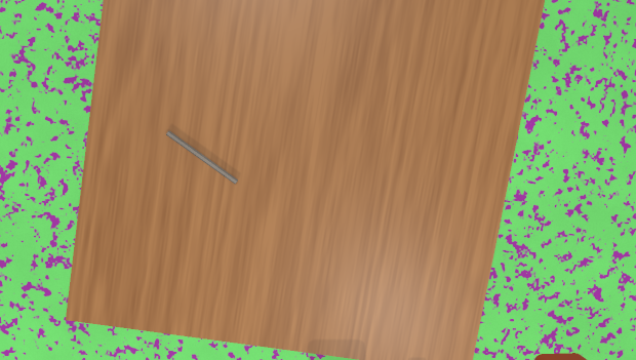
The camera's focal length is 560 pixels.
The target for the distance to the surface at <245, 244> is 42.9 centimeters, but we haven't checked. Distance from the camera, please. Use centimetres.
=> about 32.9 centimeters
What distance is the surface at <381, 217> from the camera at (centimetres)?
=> about 33.1 centimeters
